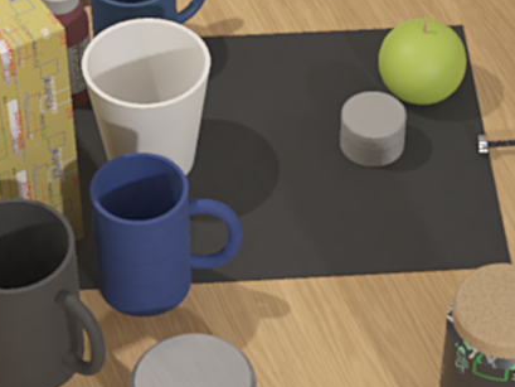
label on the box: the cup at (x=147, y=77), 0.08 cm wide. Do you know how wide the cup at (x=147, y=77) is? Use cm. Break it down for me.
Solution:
0.08 cm can't be right, so I'll go by the picture.
Depth ≈ 142.7 cm
Opposite edges: (85, 82), (202, 102)
Span in the image = √((202 - 85)² + (102 - 82)²) = 119 px
Focal length ≈ 2000 px
Actual span = depth · span in the image / focal length = 142.7 · 119 / 2000 = 8.5 cm
